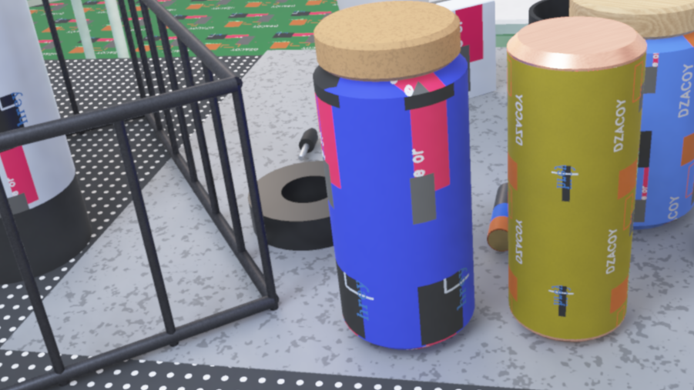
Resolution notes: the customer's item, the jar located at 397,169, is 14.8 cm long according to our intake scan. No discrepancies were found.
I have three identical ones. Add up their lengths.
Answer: 44.4 cm
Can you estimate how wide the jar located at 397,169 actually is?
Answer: 5.9 cm
